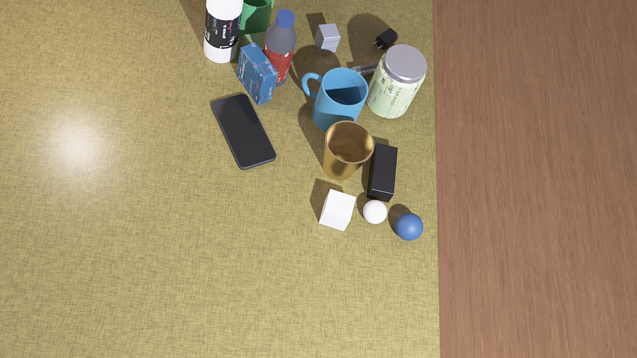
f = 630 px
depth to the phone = 1079 millimetres
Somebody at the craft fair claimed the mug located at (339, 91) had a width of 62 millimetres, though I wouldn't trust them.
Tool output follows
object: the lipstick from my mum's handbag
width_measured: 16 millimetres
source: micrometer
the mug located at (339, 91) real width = 97 millimetres
